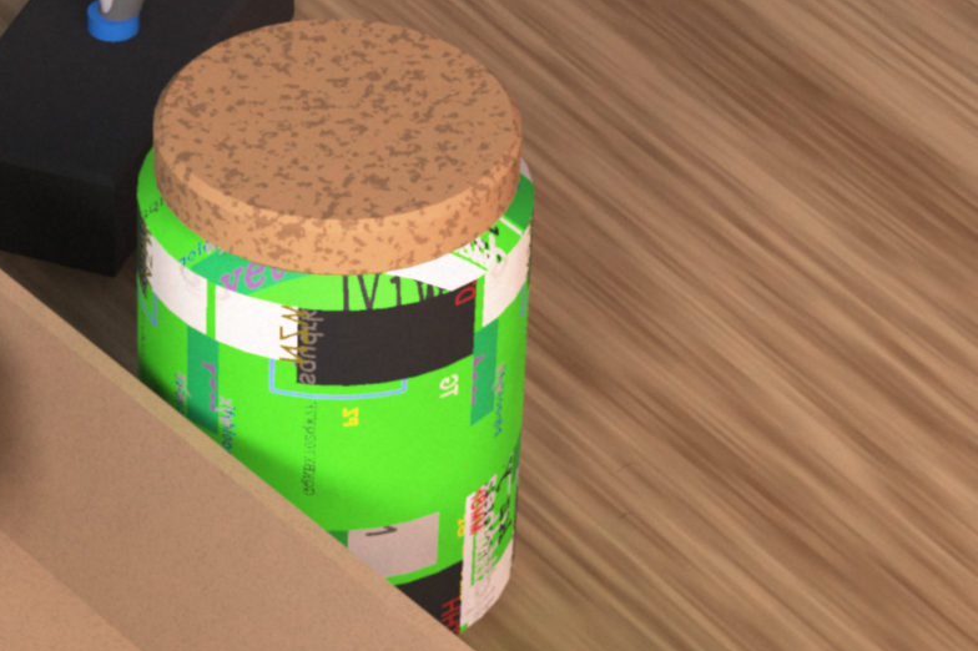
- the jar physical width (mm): 86
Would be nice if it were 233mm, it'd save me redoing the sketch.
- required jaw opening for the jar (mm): 86
